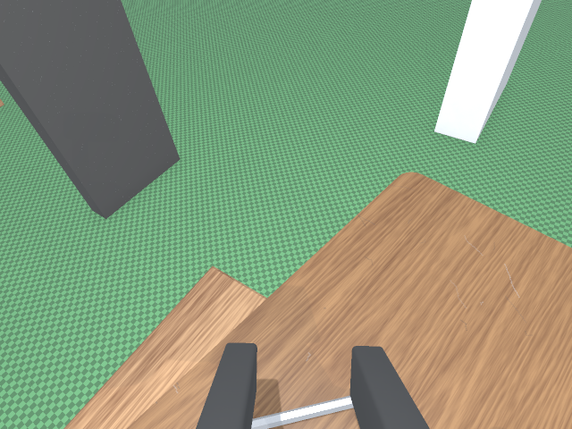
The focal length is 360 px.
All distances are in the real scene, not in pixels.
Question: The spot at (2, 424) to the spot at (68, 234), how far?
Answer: 694 mm or so.

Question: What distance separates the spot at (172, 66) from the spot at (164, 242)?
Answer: It comes to 1486 mm.

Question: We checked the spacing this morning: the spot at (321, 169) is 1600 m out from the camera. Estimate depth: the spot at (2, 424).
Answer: Close to 1030 mm.

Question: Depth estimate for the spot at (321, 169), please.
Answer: I think there's been a mix-up: it looks like 1642 mm, not 1600 m.

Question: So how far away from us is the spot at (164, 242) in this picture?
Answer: Looks like 1425 mm.

